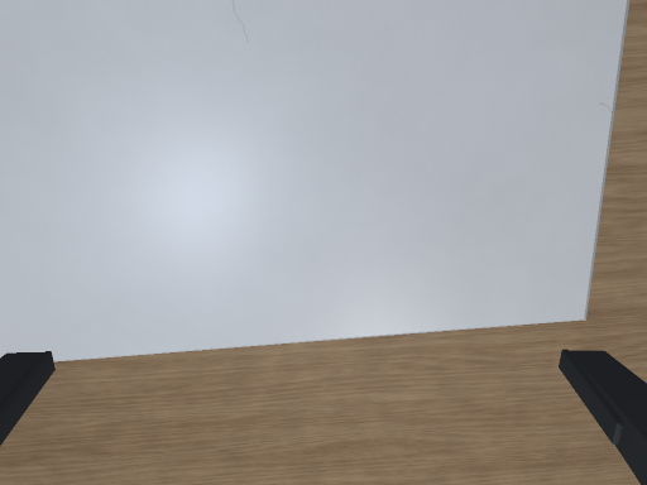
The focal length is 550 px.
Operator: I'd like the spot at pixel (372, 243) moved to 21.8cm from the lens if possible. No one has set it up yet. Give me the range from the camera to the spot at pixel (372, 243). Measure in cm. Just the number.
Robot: 21.3
